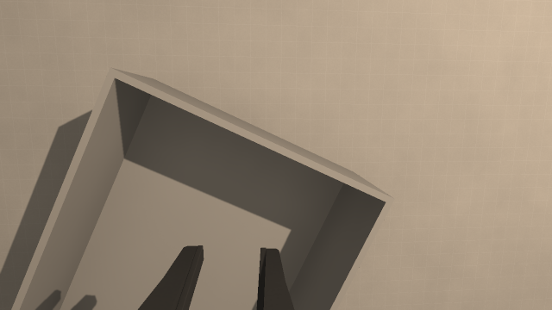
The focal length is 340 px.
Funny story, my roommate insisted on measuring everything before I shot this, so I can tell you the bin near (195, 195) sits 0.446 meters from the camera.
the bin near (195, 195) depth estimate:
0.446 meters
